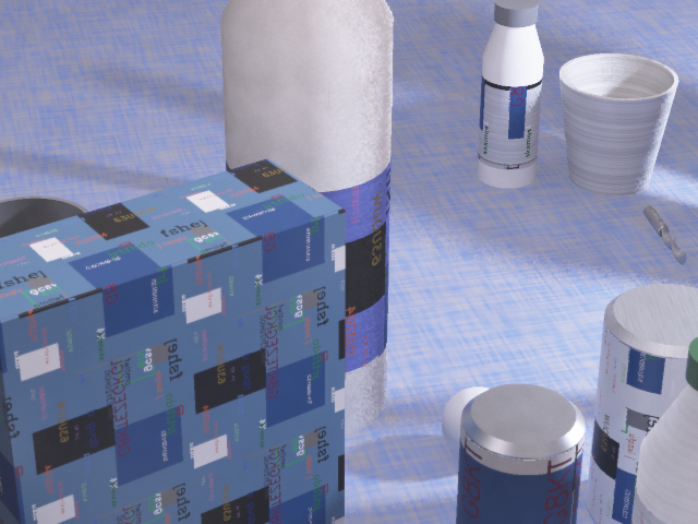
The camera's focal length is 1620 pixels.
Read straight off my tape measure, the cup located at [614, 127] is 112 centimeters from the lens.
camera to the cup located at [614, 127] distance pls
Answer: 112 centimeters
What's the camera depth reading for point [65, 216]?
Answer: 96 centimeters
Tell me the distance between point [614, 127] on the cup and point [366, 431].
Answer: 33 centimeters
